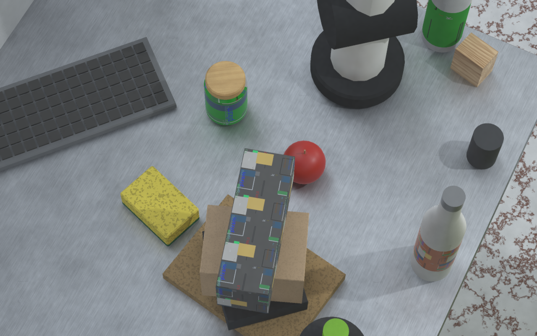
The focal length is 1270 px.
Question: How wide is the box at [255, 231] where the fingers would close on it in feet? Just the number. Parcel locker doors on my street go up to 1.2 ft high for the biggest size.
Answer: 0.2

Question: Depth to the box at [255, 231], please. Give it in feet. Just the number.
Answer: 5.3

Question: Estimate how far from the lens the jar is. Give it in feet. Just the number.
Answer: 6

